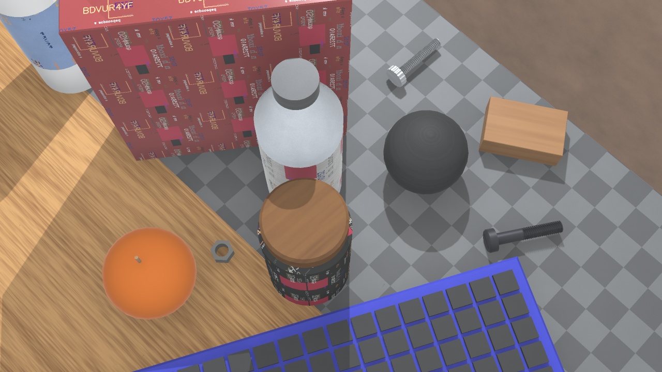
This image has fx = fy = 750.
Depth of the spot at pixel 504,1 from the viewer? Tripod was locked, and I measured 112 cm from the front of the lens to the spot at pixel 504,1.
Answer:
112 cm
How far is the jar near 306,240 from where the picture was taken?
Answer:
approximately 57 cm
